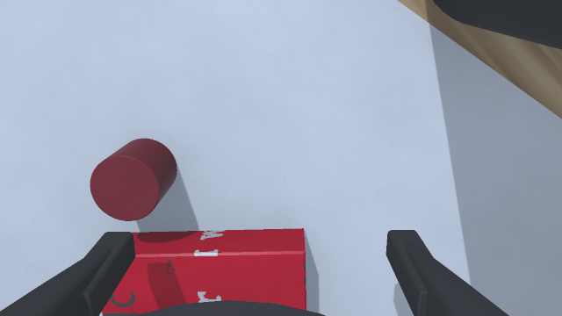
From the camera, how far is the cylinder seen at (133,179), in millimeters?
149
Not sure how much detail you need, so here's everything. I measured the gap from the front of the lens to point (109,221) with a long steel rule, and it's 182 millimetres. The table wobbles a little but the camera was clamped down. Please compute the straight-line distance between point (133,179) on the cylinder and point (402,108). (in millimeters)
102
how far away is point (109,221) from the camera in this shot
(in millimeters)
182
